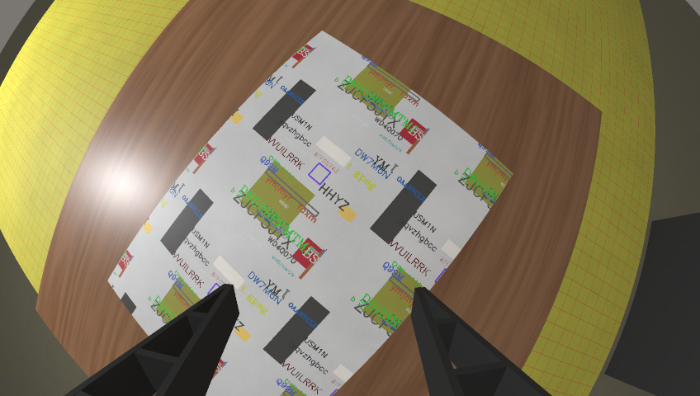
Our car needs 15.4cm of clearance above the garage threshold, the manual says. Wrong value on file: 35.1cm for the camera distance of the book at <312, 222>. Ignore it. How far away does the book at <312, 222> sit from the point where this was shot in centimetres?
Approximately 16.2 cm

